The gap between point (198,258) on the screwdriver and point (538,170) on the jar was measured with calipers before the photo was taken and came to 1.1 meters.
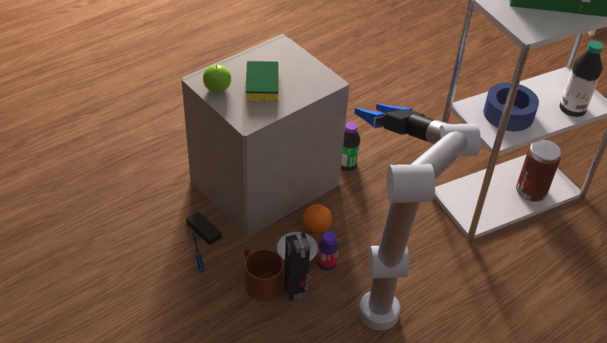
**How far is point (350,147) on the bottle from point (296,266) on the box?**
0.57 meters

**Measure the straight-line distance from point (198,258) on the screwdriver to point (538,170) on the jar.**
1.1 meters

